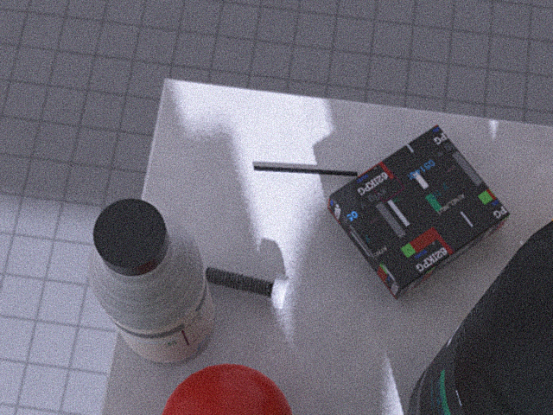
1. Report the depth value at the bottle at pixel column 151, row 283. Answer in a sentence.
It's roughly 0.431 metres from the lens.
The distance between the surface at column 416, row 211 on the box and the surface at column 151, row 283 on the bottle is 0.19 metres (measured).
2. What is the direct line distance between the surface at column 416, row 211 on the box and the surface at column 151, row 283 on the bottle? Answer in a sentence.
It's 0.19 metres, as stated.
